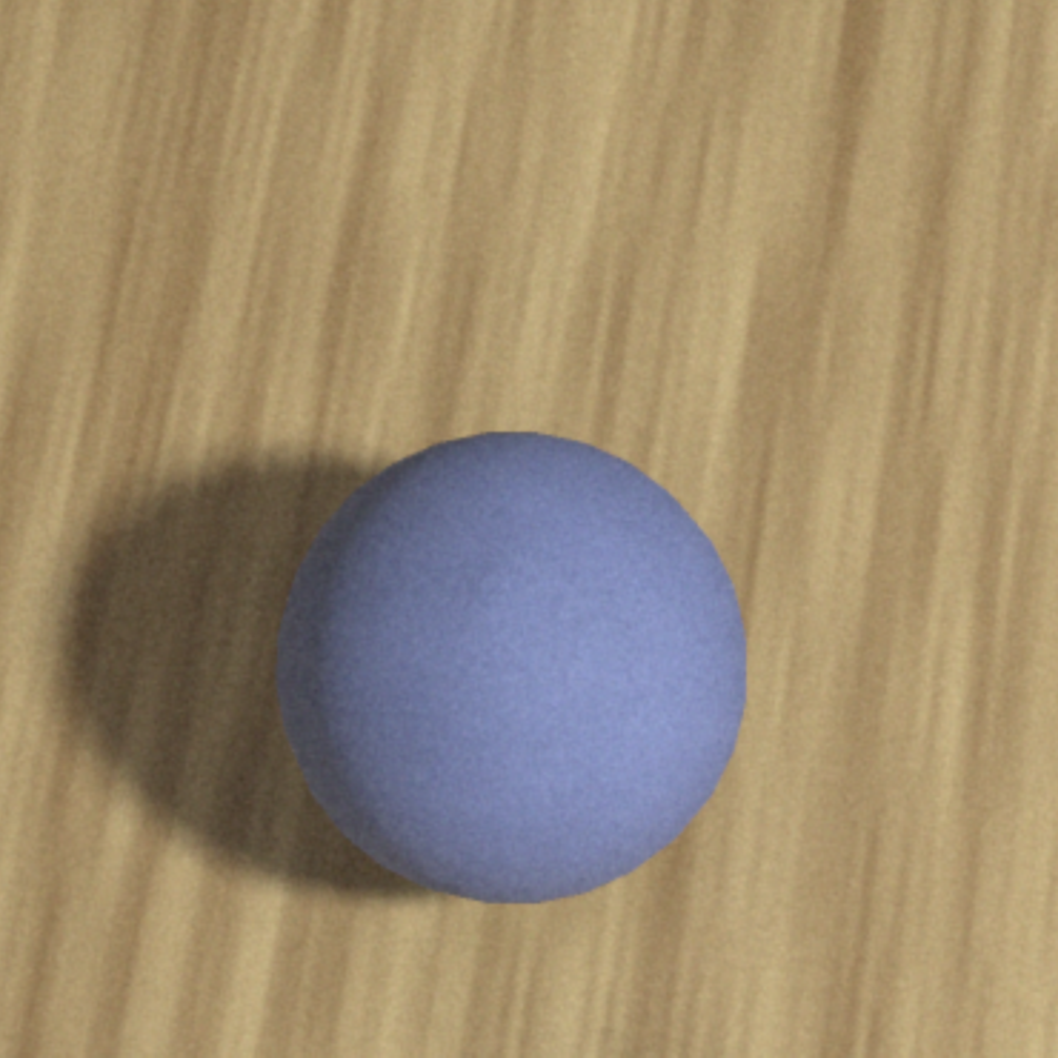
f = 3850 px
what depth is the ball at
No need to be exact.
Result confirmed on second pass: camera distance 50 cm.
50 cm.

